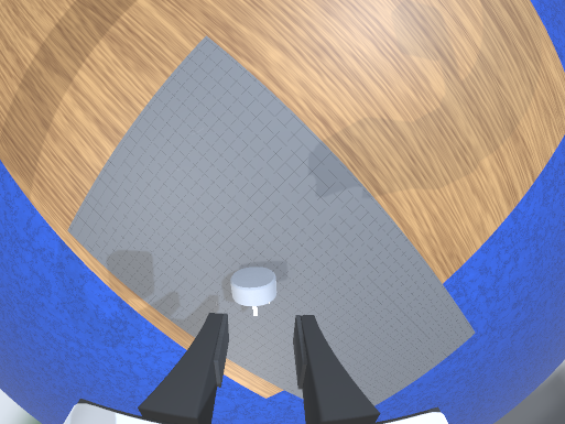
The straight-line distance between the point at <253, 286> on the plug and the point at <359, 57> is 232 millimeters.
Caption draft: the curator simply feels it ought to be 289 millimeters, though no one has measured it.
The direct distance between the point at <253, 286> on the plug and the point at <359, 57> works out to 232 millimeters.
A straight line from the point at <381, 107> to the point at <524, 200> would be 1483 millimeters long.
